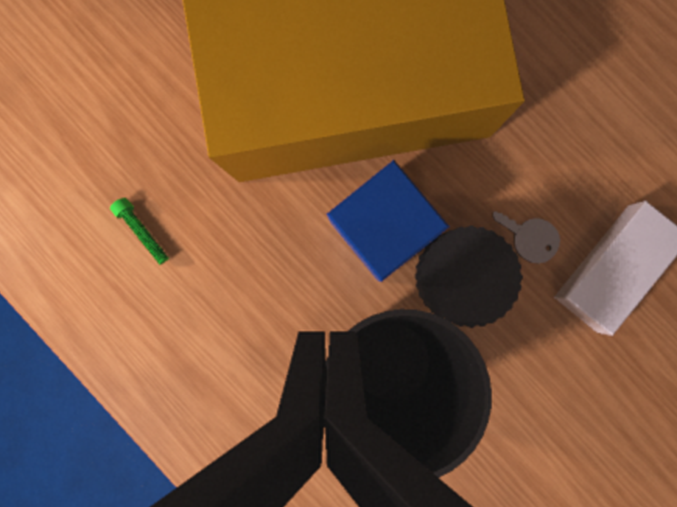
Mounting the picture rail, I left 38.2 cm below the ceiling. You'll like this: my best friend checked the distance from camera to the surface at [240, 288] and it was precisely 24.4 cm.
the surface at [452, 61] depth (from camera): 19.4 cm
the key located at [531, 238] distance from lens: 23.8 cm
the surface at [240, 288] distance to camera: 24.4 cm
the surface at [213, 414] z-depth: 24.2 cm
